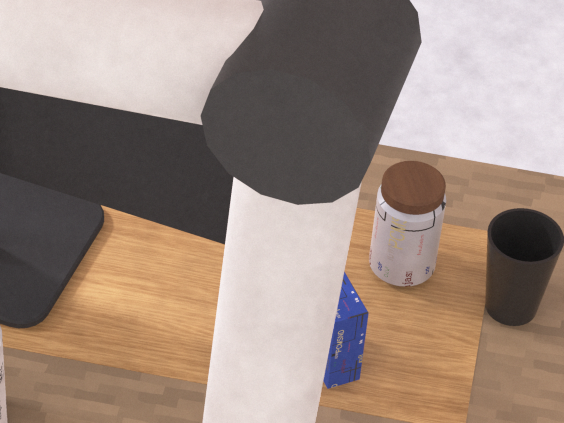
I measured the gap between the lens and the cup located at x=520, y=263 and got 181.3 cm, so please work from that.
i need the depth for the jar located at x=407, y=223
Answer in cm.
Depth: 184.5 cm.

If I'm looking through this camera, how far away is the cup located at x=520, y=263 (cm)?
It's 181.3 cm away.

